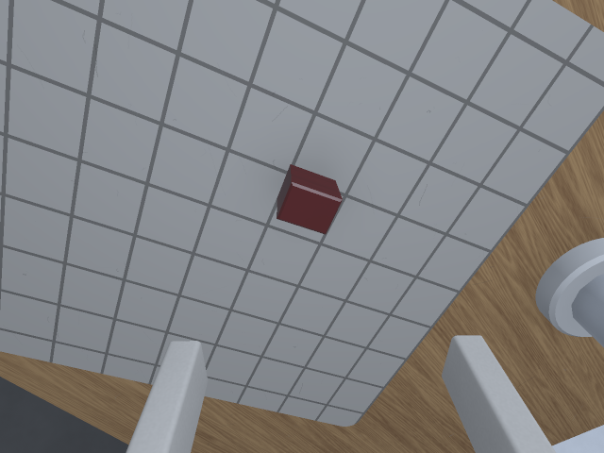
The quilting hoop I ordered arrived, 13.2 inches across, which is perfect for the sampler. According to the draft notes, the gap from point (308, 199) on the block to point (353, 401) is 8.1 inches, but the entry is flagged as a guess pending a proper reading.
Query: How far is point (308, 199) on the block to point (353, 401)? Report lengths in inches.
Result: about 9.8 inches
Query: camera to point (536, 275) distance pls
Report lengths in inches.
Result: about 11.5 inches
